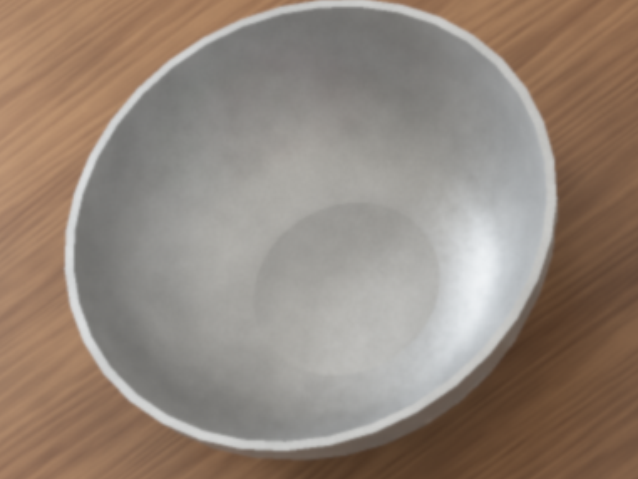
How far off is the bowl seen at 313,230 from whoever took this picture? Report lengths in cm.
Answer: That's 88.2 cm.
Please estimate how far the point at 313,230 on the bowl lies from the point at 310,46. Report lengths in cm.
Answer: Close to 6.5 cm.
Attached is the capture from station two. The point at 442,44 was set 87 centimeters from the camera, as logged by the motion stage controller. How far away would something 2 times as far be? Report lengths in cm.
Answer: Going by the figure you gave, it's 174 cm.
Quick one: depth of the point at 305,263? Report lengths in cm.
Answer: 89.7 cm from the camera.
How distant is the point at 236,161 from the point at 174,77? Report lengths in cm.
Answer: 4.2 cm
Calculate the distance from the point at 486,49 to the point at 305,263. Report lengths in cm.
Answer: Straight line: 10.6 cm.
